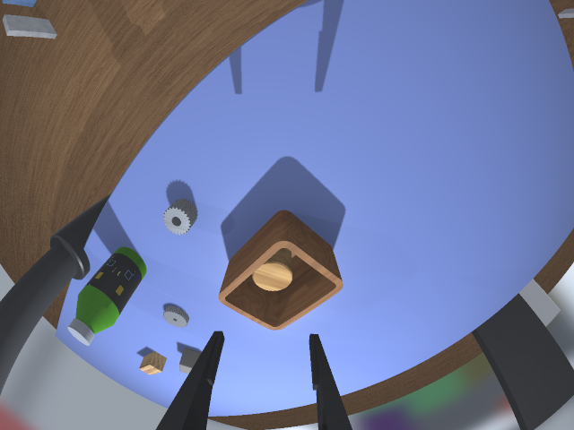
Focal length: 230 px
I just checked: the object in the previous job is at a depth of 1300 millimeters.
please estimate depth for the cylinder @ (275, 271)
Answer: 199 millimeters
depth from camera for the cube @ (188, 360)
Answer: 328 millimeters
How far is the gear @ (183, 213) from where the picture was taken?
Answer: 199 millimeters
